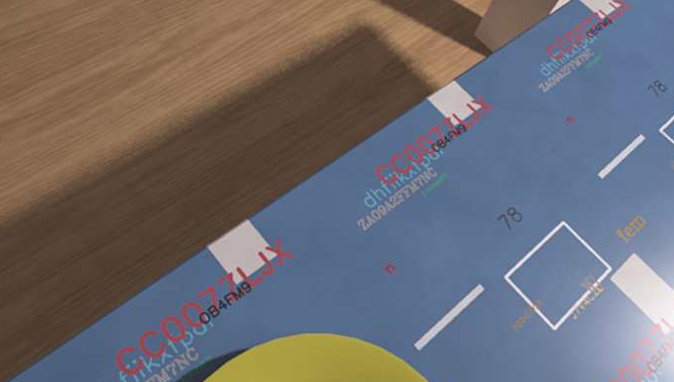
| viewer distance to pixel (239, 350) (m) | 0.294 |
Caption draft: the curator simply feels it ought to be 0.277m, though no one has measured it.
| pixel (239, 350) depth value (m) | 0.294 |
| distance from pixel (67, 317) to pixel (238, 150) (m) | 0.537 |
